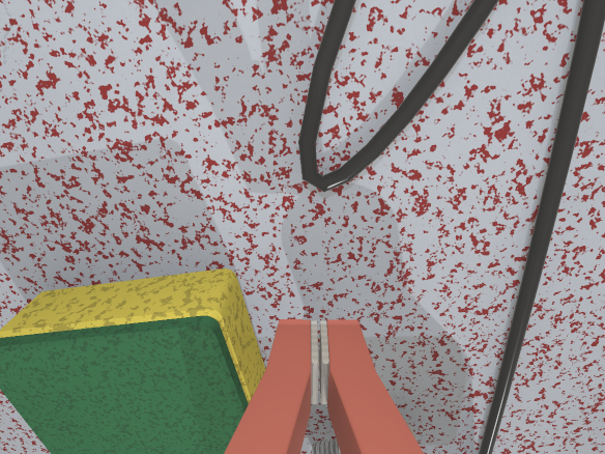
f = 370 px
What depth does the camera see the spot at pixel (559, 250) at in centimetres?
About 11.5 centimeters from the camera.
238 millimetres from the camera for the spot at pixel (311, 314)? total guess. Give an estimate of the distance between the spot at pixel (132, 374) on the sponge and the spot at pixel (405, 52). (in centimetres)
Just about 11.4 centimeters.
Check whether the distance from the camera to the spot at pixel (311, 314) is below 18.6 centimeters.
yes
